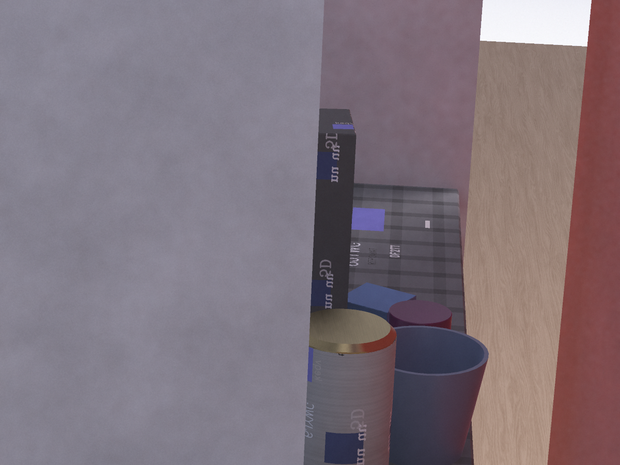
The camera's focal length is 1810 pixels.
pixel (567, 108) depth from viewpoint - 4974 mm.
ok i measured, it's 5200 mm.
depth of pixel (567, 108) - 5200 mm.
